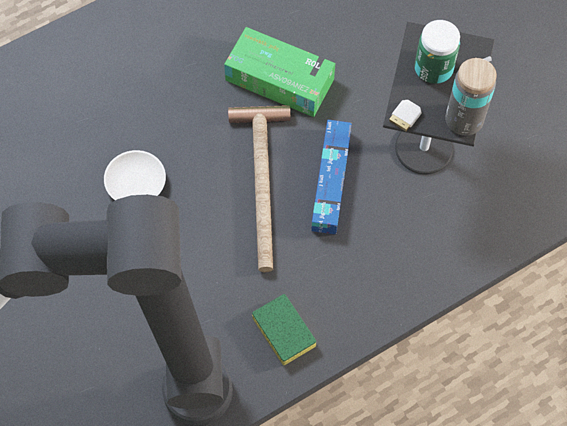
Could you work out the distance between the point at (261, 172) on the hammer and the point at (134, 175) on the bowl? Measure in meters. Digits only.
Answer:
0.22
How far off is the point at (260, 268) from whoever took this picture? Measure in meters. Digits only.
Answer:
2.04
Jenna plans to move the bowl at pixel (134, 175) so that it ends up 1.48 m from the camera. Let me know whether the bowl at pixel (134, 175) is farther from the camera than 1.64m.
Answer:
yes
